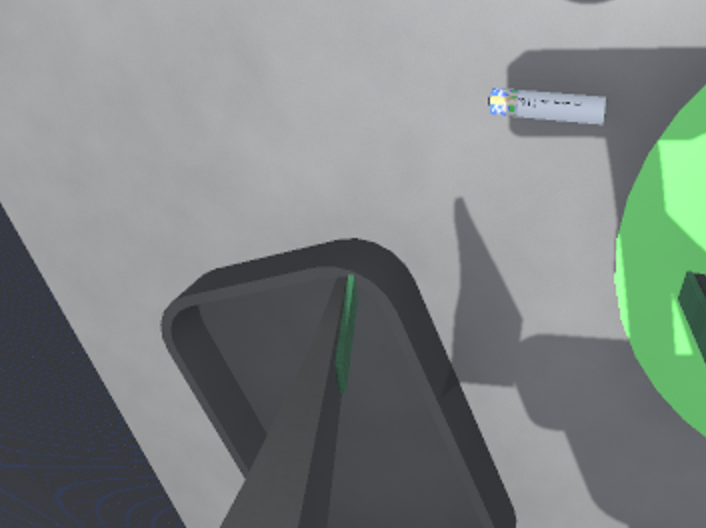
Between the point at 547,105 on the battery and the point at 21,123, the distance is 273 millimeters.
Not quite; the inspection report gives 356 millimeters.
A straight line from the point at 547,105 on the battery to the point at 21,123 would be 356 millimeters long.
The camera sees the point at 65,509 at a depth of 3264 millimeters.
